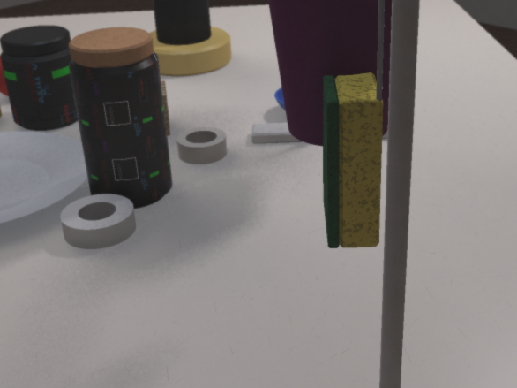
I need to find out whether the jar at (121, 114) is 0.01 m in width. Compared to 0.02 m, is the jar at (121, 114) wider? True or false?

true

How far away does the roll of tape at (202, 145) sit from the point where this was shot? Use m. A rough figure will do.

around 0.76 m

